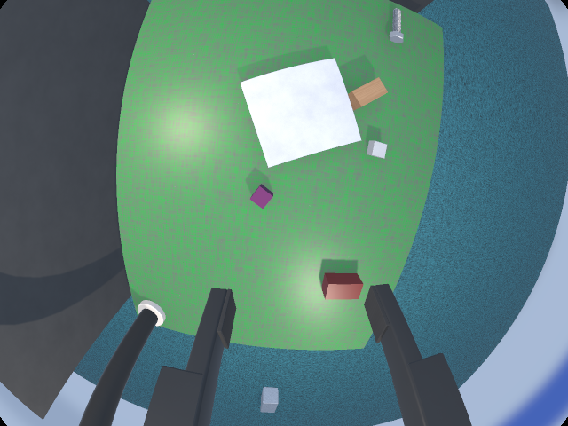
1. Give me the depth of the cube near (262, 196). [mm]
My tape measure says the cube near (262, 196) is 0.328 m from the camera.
328 millimeters.
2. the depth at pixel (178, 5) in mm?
About 239 millimeters.
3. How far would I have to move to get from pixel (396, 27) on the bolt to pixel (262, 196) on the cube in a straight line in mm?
About 392 millimeters.
